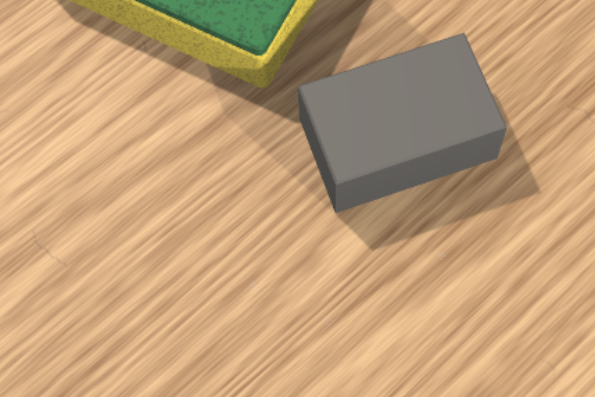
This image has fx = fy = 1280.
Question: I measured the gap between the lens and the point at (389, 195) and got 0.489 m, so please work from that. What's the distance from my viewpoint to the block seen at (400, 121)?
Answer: ~0.466 m

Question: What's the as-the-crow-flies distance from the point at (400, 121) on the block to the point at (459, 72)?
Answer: ~0.03 m

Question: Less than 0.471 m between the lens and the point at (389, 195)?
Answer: No

